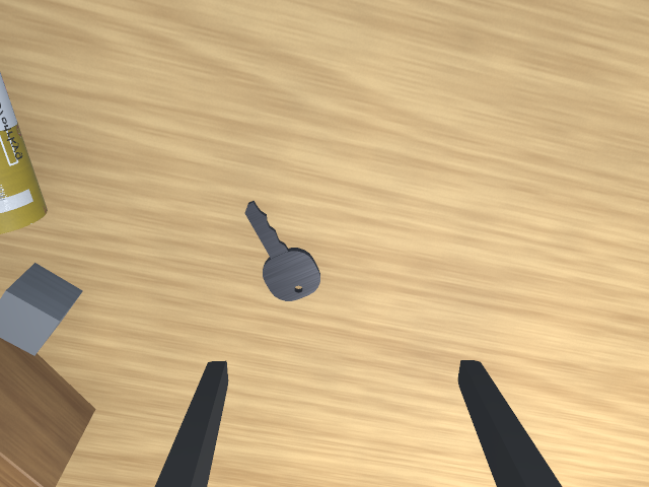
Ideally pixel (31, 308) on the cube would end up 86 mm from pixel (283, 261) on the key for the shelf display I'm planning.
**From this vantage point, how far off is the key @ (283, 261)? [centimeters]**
22.2

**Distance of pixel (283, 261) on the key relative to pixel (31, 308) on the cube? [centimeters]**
11.1

